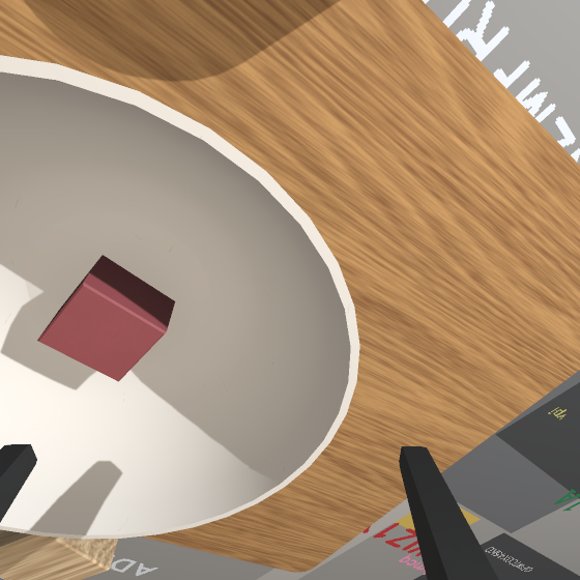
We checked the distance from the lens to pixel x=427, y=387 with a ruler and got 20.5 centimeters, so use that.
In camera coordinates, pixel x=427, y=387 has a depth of 20.5 centimeters.
